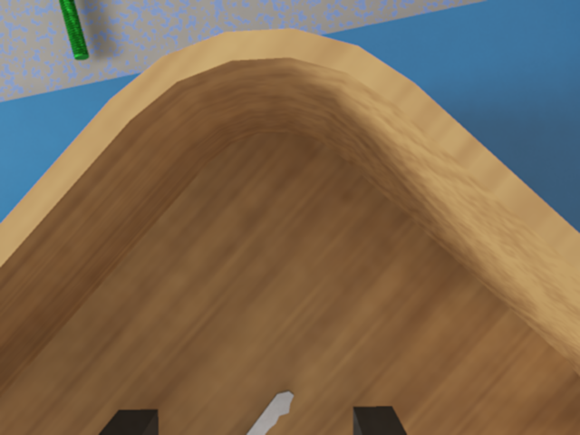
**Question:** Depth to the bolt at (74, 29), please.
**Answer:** about 15.5 centimetres

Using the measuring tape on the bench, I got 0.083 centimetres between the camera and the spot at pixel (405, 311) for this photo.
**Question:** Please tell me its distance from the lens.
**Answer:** I think there's been a mix-up: it looks like 16 centimetres, not 0.083 centimetres.

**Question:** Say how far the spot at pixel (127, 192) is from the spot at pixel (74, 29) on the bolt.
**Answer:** about 8.2 centimetres

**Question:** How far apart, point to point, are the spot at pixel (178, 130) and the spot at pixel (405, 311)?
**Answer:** about 9.9 centimetres

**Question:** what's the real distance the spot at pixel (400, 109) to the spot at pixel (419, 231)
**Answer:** about 8.8 centimetres

